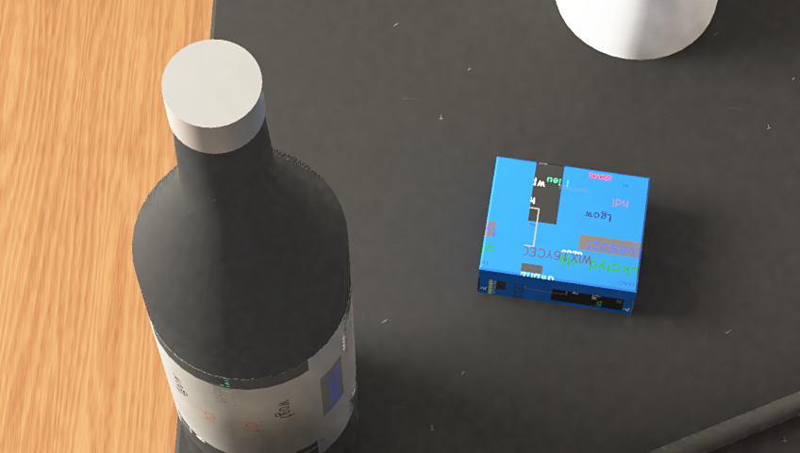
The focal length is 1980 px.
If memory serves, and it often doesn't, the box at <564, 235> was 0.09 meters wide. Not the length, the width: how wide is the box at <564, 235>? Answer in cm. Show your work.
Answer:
Distance ≈ 86.9 cm
Endpoints: (487, 224), (641, 246)
Size in the image = √((641 − 487)² + (246 − 224)²) = 156 px
Physical size = distance × size in the image / focal length = 86.9 × 156 / 1980 = 6.8 cm
